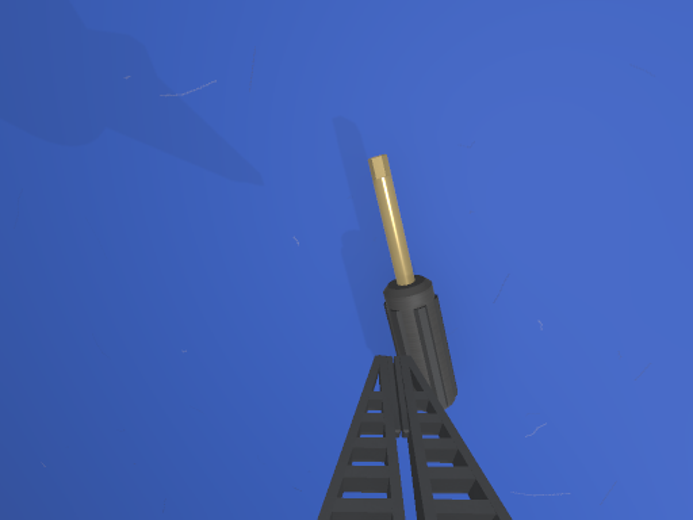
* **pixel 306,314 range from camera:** 205 millimetres
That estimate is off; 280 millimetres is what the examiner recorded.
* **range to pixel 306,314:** 280 millimetres
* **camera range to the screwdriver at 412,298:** 222 millimetres
